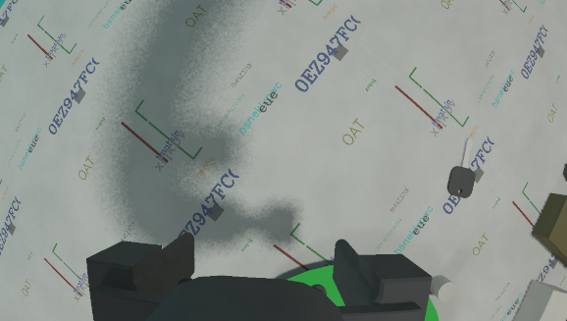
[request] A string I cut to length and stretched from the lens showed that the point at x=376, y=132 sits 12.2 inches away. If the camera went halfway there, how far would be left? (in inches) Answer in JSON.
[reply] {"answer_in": 6.1}
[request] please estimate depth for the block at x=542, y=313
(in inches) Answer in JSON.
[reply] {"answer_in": 10.8}
